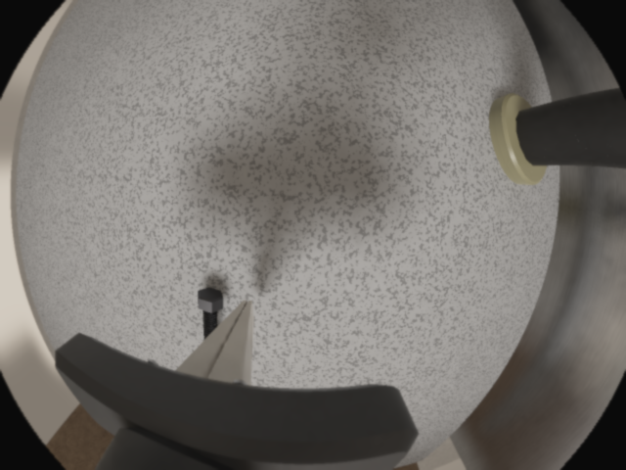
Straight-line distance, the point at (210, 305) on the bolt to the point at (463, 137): 228 mm.
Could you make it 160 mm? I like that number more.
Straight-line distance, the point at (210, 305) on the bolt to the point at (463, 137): 228 mm.
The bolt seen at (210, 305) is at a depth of 128 mm.
